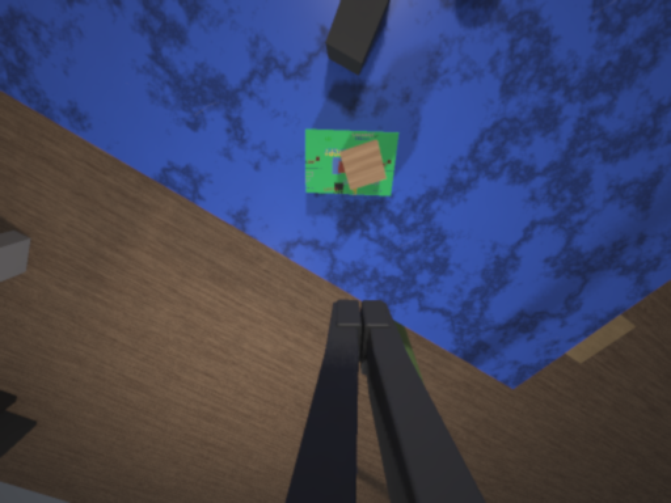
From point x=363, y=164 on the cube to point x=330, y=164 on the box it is 5 cm.
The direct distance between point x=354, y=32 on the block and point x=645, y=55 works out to 31.4 cm.
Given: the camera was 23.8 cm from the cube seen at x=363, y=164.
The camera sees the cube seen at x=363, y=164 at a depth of 23.8 cm.
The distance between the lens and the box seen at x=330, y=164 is 27.4 cm.
